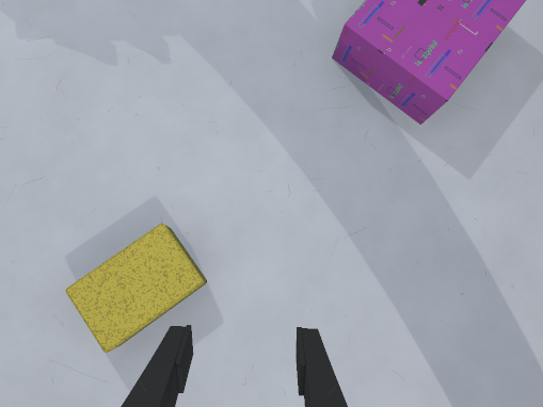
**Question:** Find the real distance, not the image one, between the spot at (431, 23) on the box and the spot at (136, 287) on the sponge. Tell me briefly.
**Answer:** The distance is about 327mm.

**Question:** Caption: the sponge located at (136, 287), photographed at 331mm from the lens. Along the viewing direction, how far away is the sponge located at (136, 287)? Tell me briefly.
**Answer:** Depth: 331mm.

